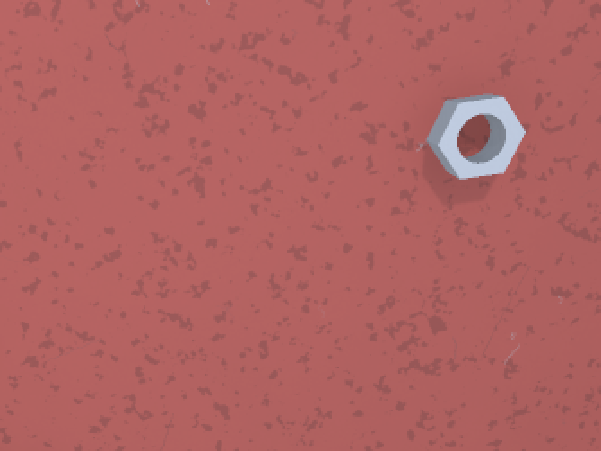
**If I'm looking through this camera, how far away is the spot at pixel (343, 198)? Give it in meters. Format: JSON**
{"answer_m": 0.166}

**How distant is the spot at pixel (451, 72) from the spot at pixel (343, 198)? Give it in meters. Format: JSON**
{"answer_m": 0.035}

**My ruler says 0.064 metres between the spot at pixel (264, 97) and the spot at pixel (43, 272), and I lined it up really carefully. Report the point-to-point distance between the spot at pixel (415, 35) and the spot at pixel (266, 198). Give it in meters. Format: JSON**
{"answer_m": 0.046}

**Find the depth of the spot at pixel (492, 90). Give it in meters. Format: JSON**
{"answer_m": 0.162}

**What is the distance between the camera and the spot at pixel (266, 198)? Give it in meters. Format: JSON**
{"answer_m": 0.16}

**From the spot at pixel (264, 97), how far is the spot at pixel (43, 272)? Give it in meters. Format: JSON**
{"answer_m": 0.064}

